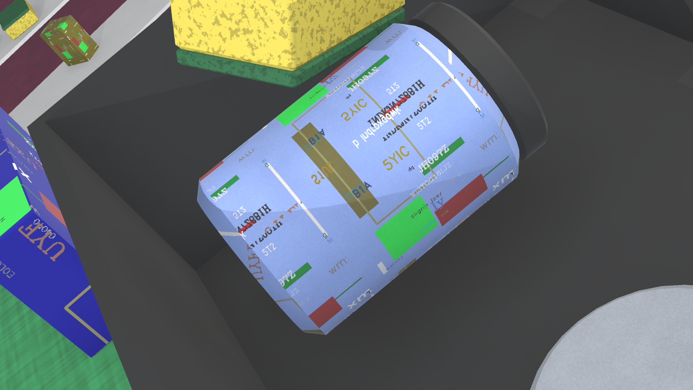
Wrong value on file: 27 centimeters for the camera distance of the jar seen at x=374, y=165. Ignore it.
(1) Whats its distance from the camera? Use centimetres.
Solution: 34.5
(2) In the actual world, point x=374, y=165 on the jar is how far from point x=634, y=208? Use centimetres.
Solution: 10.9
